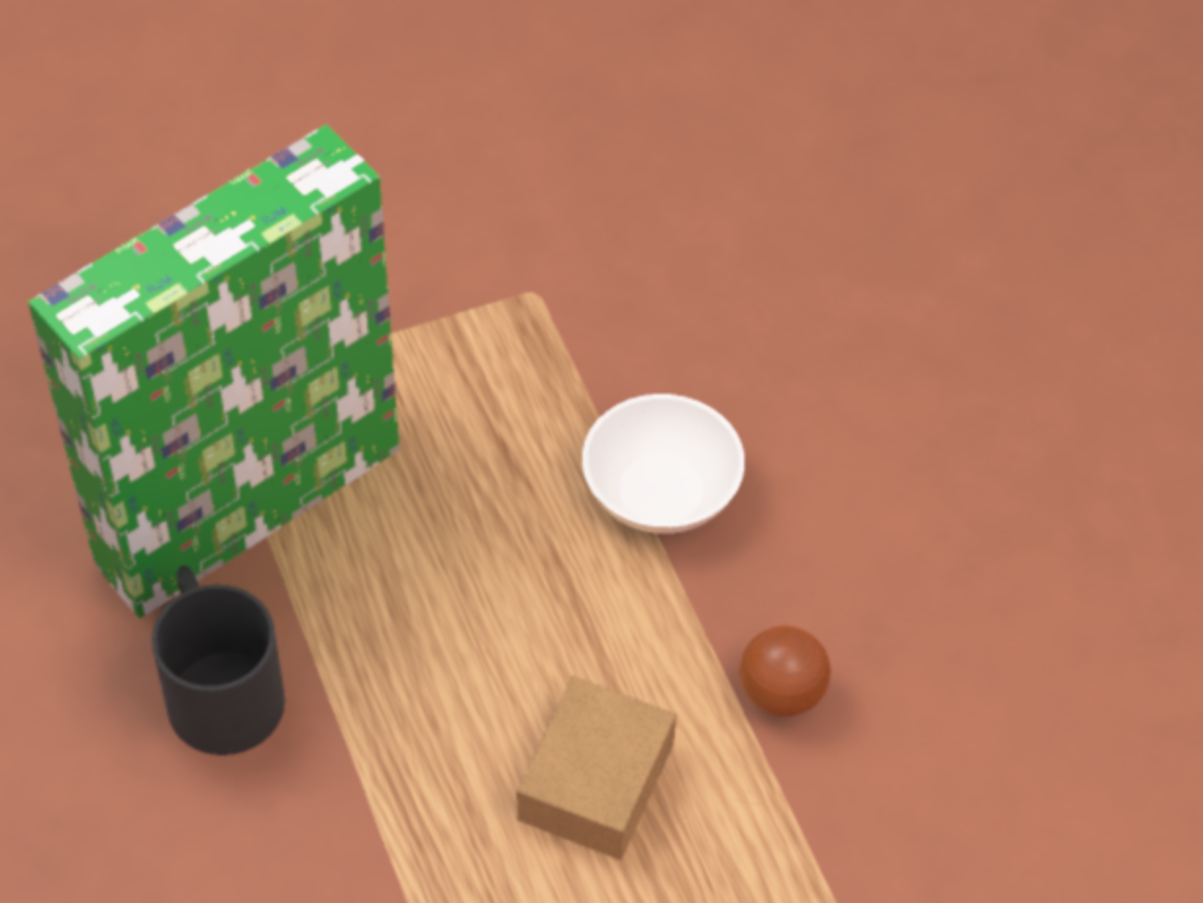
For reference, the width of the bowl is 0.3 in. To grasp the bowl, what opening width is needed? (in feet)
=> About 0.3 ft, going by the photo. Is 0.3 in a typo?
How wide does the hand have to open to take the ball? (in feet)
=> 0.2 ft.
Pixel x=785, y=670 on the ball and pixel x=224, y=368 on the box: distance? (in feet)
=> 1.3 ft.
